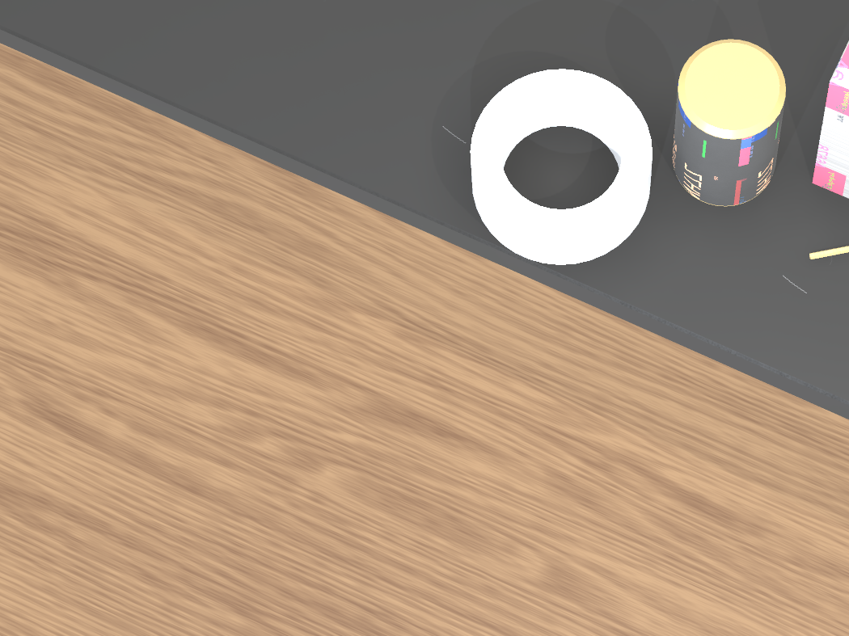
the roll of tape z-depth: 8.1 ft.
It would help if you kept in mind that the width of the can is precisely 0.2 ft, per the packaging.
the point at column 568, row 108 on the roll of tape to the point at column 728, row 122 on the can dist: 0.4 ft.
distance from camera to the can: 7.3 ft.
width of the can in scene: 0.2 ft.
